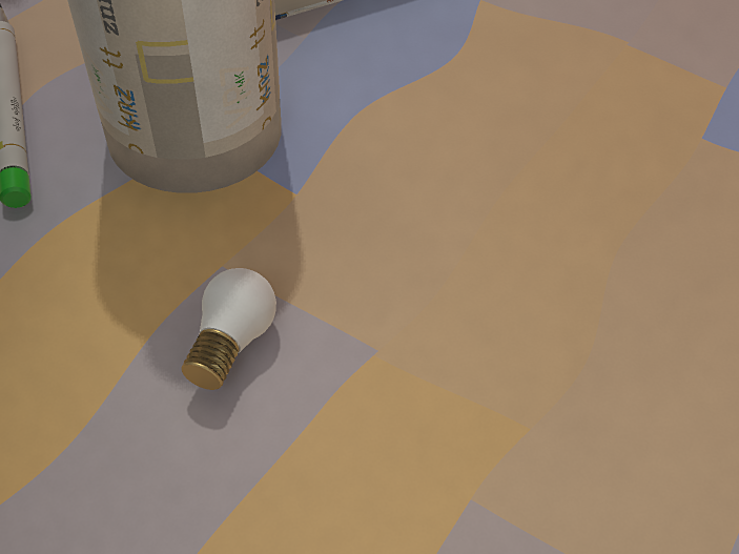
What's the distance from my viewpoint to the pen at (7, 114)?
around 29.1 cm
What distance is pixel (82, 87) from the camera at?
around 31.4 cm
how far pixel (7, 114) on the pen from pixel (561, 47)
around 20 cm
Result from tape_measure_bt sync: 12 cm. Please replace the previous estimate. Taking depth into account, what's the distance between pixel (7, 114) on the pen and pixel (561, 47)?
12 cm
